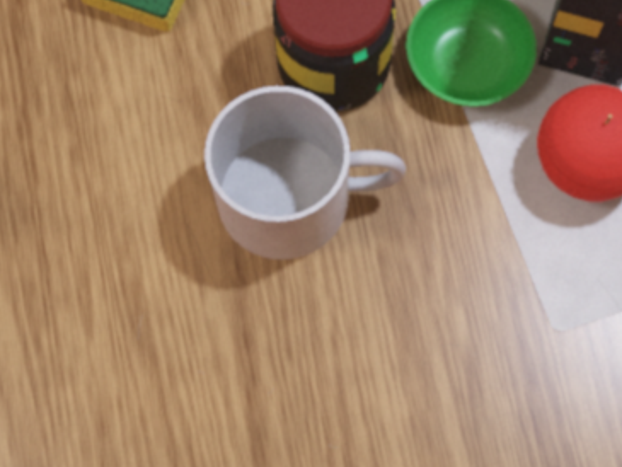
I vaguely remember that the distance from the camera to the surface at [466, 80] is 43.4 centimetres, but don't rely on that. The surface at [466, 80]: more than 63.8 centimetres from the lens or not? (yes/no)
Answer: Yes
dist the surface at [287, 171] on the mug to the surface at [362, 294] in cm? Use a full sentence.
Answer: Going straight from the surface at [287, 171] on the mug to the surface at [362, 294] covers 10 centimetres.
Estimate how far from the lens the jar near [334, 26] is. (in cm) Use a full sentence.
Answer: The distance between the lens and the jar near [334, 26] is 78.9 centimetres.
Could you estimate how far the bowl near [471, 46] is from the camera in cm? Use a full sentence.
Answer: The range from the camera to the bowl near [471, 46] is 88.7 centimetres.
